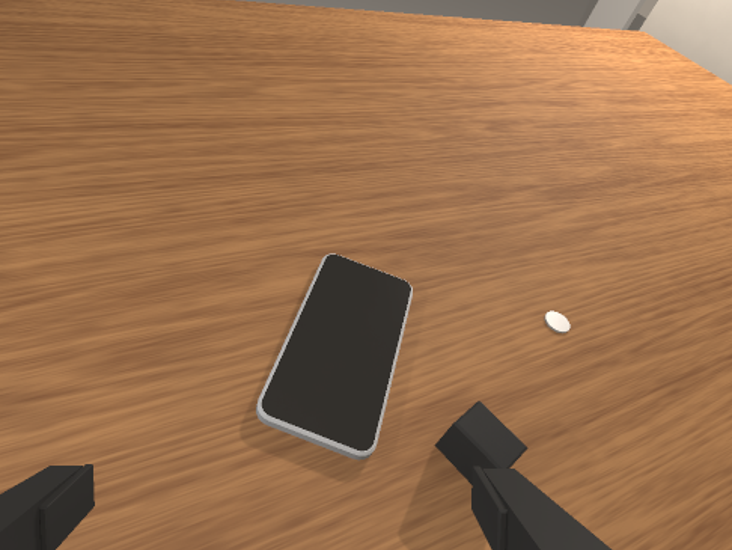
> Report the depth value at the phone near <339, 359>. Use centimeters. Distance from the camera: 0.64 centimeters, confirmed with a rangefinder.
Roughly 30.4 centimeters. The 0.64 centimeters figure must have the wrong number or unit.
